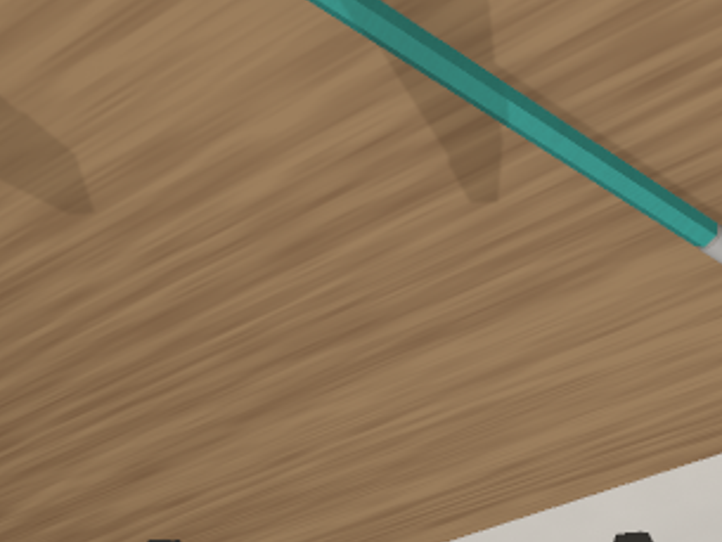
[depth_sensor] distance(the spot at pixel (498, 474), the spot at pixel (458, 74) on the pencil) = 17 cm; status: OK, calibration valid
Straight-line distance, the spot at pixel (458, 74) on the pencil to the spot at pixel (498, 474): 17 cm.
